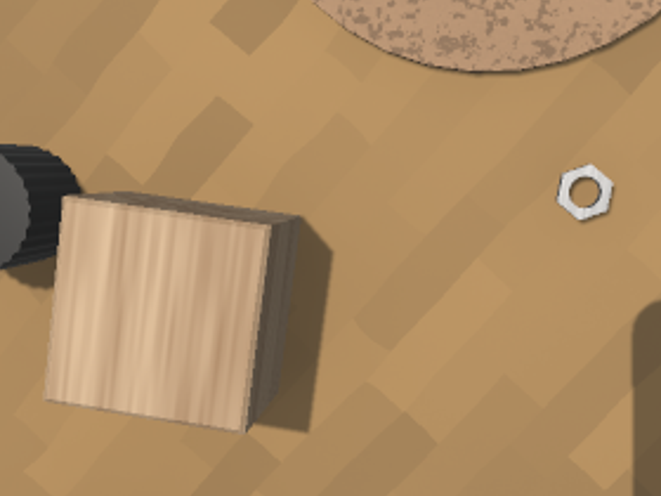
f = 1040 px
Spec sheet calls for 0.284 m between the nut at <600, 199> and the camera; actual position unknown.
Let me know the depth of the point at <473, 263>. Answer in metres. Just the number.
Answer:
0.213
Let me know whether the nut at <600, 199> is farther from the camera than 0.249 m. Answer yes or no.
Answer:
No.
